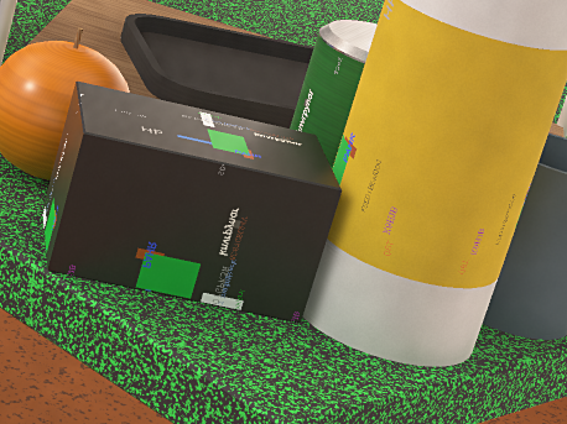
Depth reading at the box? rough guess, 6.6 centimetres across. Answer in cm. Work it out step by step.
True size ≈ 13.3 cm
Opposite edges: (52, 173), (327, 235)
Size in the image = √((327 − 52)² + (235 − 173)²) = 282 px
Focal length ≈ 2030 px
Depth = focal length × true size ÷ size in the image = 2030 × 13.3 ÷ 282 = 95.7 cm
